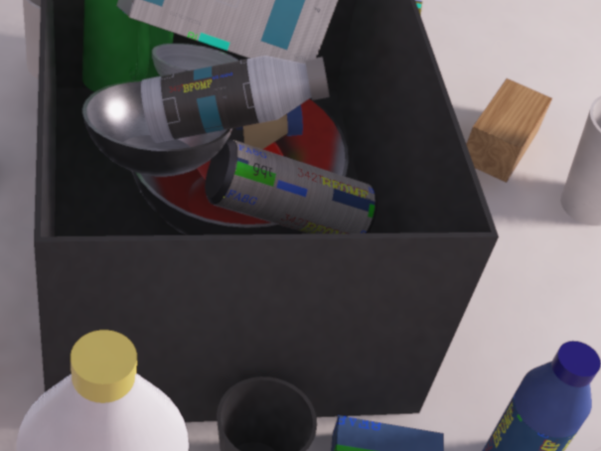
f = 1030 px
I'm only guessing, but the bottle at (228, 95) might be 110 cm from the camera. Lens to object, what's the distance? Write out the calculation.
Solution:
True size ~ 13.7 cm
Edges: (144, 112), (325, 76)
Apparent size = sqrt((325 - 144)**2 + (112 - 76)**2) = 185 px
Depth = focal length * true size / apparent size = 1030 * 13.7 / 185 = 76.3 cm
